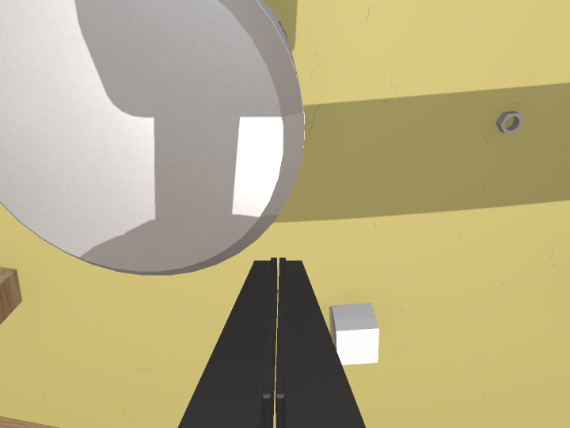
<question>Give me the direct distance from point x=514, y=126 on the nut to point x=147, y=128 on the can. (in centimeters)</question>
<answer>18.4</answer>
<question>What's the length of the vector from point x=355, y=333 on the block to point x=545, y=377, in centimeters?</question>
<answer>15.8</answer>
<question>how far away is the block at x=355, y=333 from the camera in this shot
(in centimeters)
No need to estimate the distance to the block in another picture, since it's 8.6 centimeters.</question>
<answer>22.3</answer>
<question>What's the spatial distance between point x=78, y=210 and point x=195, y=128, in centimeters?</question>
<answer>3</answer>
